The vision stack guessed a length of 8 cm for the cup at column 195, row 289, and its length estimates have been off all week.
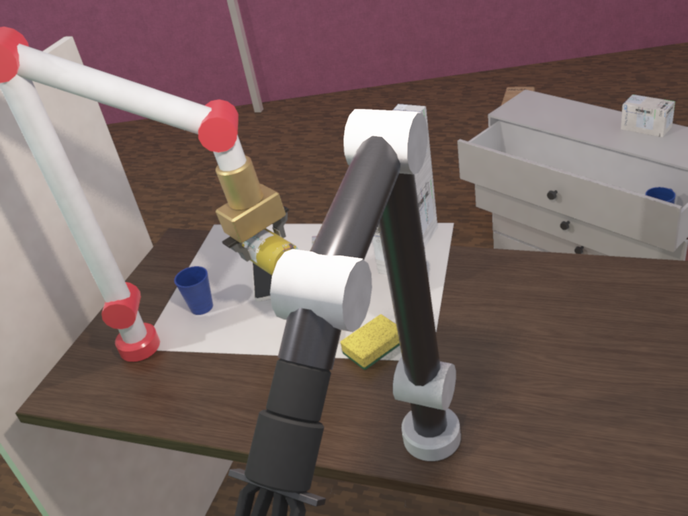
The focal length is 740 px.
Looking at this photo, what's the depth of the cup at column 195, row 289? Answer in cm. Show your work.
Real span ≈ 9.7 cm
Edge pixels: (186, 268), (209, 311)
Span in the image = sqrt((209 - 186)^2 + (311 - 268)^2) = 49 px
Distance = focal length * real span / span in the image = 740 * 9.7 / 49 = 146.5 cm
